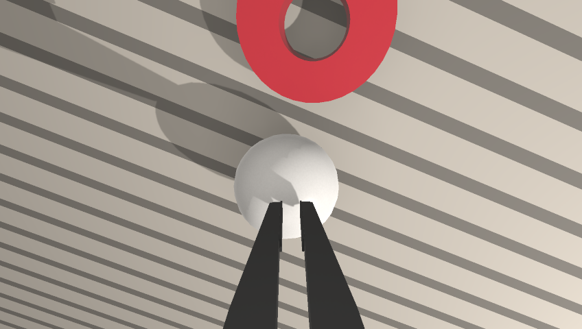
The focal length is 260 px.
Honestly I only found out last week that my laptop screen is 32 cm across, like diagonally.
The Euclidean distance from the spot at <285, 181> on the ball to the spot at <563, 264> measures 21 cm.
